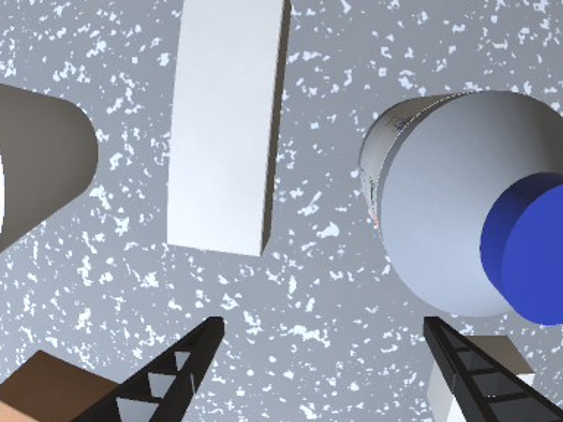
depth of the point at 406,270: 11 cm
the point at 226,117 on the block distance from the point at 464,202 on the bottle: 11 cm
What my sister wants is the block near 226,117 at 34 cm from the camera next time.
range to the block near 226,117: 17 cm
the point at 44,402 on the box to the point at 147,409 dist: 16 cm
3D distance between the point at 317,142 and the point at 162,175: 8 cm
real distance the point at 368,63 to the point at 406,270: 12 cm
